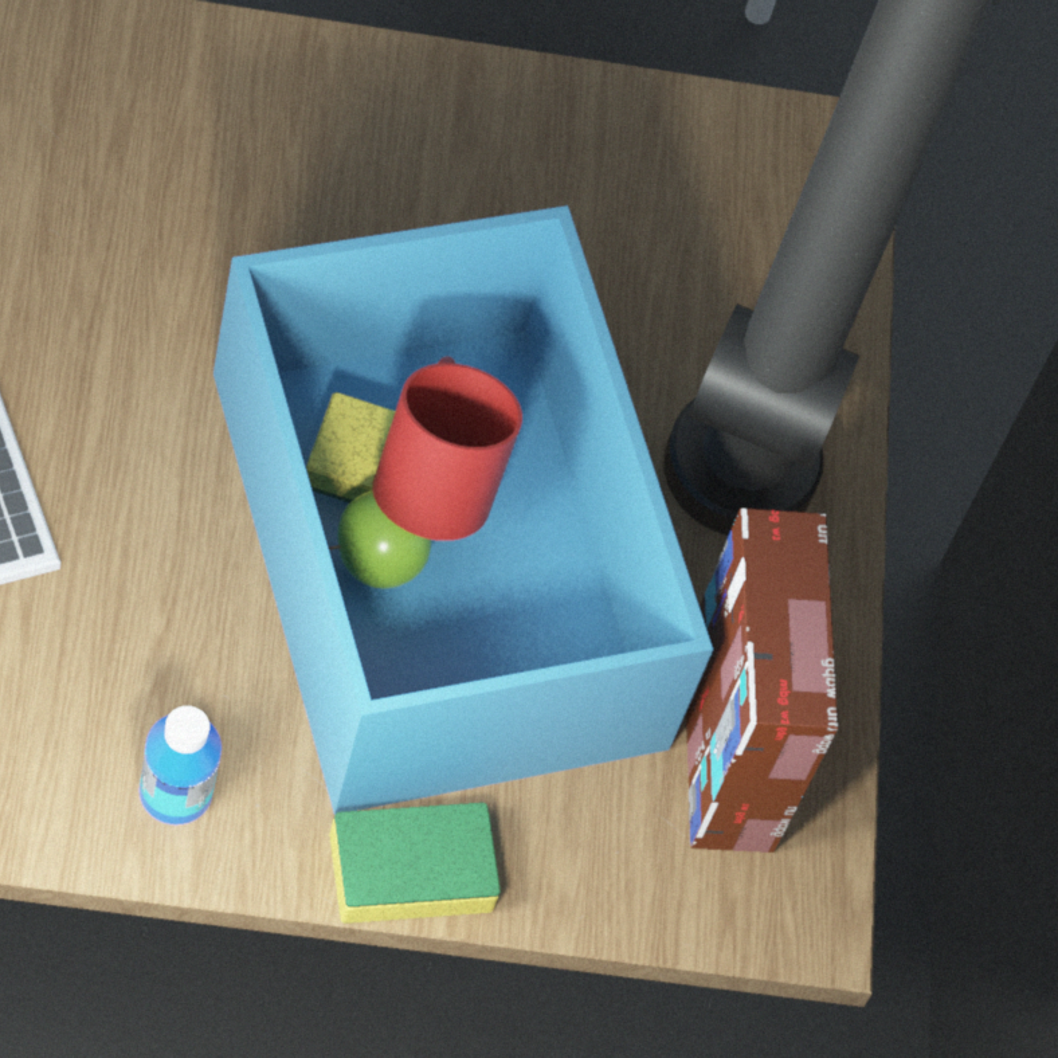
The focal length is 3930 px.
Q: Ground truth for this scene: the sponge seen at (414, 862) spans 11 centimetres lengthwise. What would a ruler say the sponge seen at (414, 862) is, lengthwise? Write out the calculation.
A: True size = 11.0 cm (given)
So the length is 11.0 cm.
